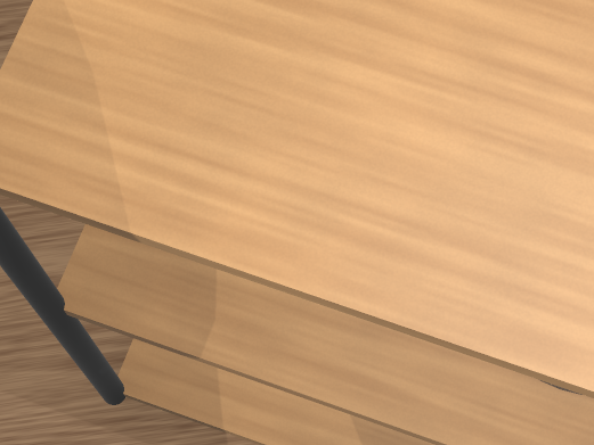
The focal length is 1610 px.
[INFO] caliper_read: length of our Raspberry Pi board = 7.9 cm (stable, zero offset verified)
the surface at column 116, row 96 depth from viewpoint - 45.2 cm
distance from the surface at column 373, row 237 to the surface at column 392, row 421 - 13.7 cm
